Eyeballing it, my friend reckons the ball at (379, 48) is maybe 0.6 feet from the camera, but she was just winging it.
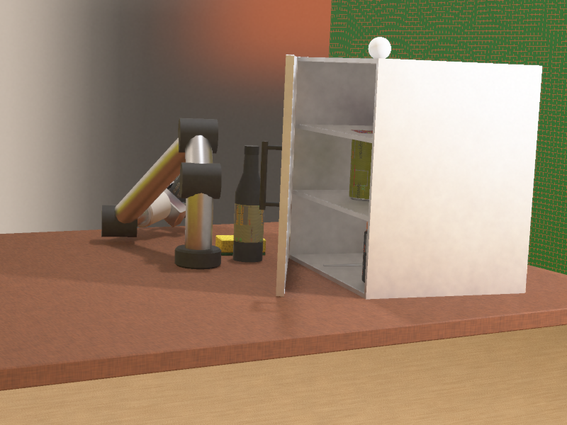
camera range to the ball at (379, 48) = 6.6 feet
